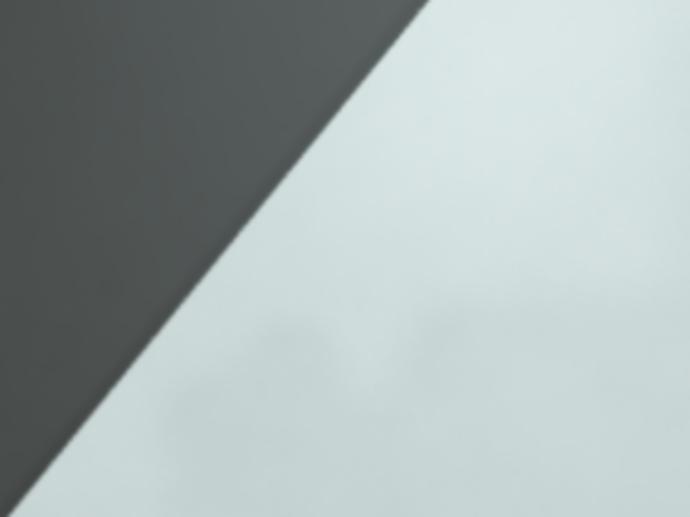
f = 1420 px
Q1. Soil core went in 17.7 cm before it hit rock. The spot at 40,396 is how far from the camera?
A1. It's 28.8 cm away.

